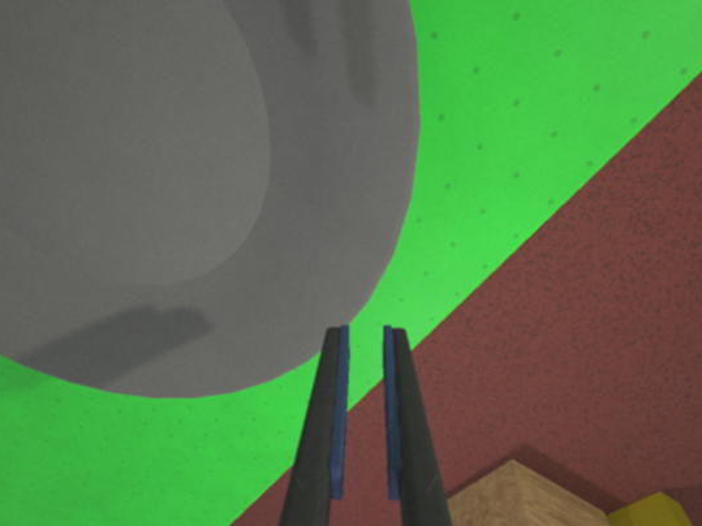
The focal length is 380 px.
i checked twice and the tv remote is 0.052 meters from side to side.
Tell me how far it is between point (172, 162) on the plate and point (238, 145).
0.029 meters

